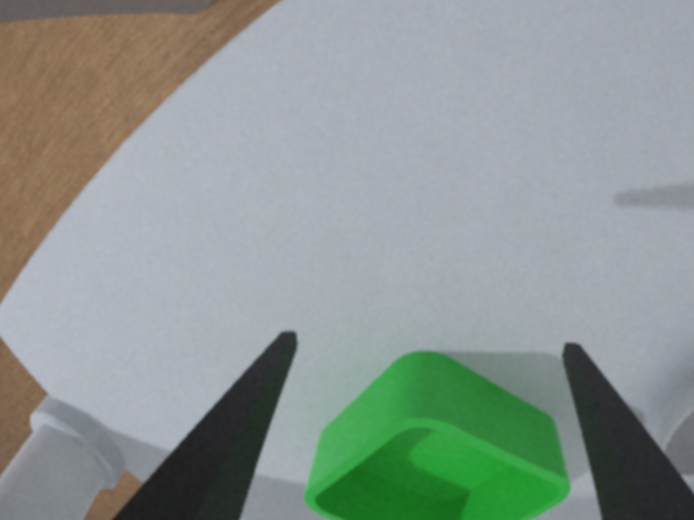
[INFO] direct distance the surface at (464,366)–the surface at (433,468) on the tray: 8.2 cm
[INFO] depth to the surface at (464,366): 20.3 cm
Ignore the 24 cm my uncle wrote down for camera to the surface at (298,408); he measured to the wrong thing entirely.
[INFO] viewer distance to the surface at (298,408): 23.9 cm
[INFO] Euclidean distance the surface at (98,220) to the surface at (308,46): 13.9 cm
